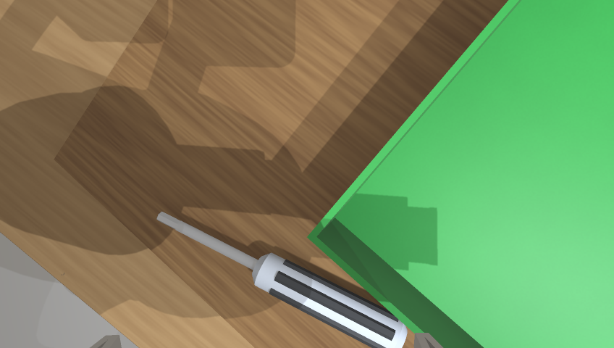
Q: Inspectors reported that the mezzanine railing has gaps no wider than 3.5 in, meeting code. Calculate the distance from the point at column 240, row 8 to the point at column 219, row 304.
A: Roughly 5.2 in
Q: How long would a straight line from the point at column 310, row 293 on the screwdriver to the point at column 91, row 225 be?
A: Roughly 4.6 in
